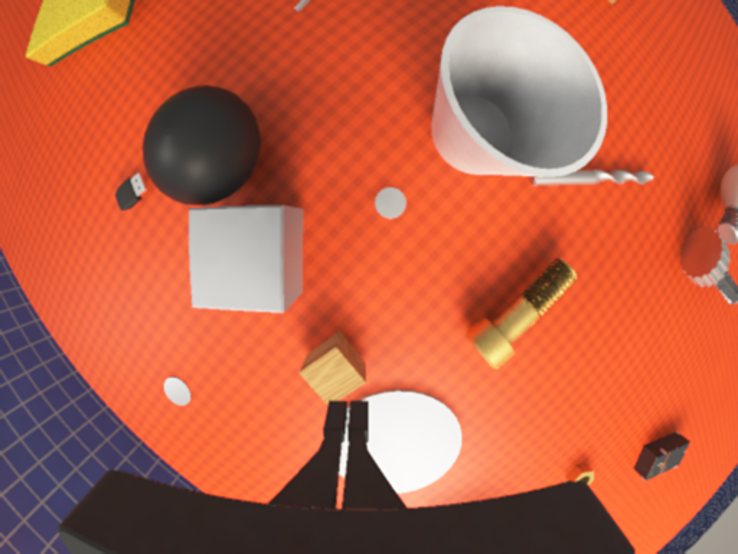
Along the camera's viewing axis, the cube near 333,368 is 7.1 inches out.
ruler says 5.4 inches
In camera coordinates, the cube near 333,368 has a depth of 5.4 inches.
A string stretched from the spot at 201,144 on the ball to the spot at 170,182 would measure 0.7 inches.
